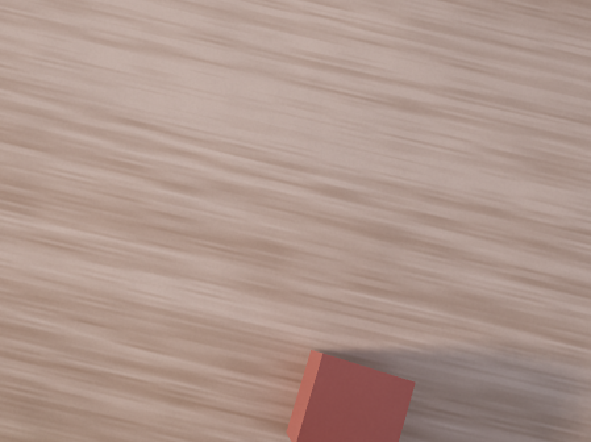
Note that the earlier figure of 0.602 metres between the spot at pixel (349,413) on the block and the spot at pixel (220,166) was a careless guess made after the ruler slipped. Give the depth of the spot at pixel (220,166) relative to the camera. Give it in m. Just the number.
0.252
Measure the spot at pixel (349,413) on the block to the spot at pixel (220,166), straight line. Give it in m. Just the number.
0.099
